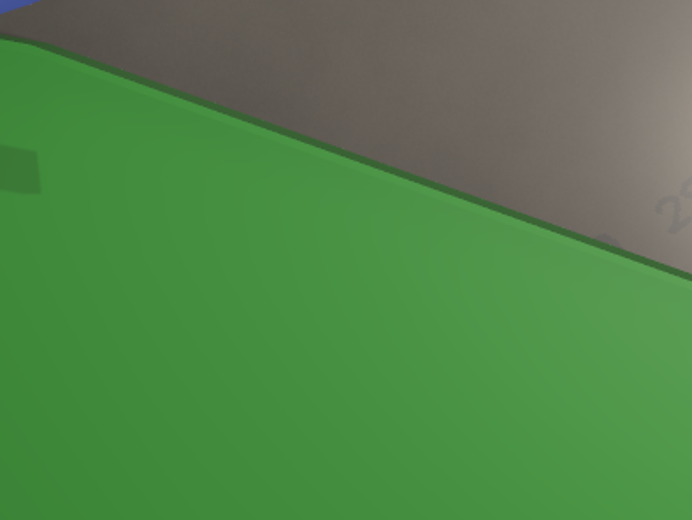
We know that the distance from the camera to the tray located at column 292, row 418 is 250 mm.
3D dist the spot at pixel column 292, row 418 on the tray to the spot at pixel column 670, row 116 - 132 mm
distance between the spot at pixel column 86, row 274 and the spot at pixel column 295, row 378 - 67 mm
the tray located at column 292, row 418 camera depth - 250 mm
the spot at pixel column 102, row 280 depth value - 240 mm
